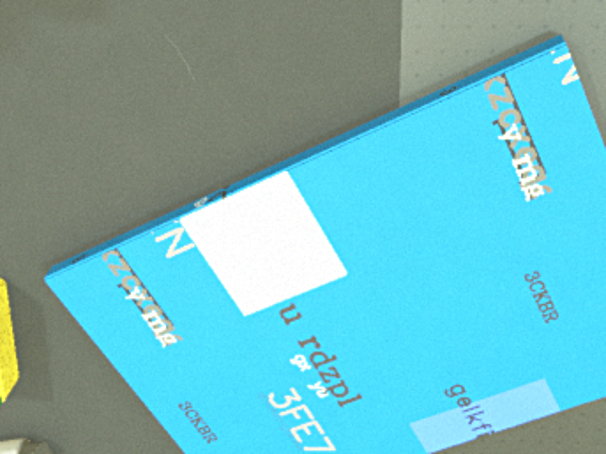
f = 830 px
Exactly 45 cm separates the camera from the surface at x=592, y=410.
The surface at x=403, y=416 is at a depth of 45 cm.
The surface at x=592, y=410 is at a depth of 45 cm.
